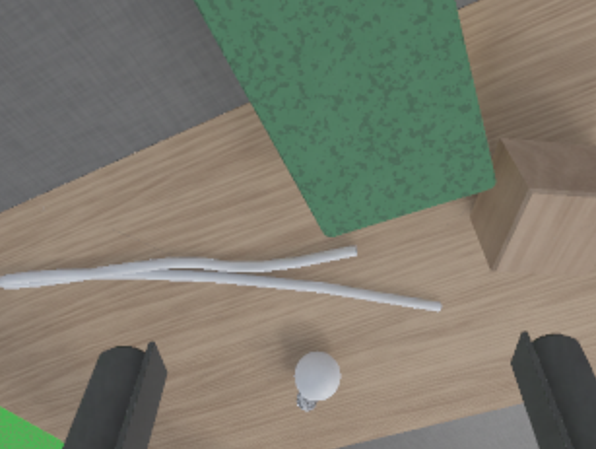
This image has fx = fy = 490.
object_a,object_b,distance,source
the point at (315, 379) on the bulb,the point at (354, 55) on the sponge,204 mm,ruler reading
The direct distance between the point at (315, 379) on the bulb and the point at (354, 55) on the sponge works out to 204 mm.
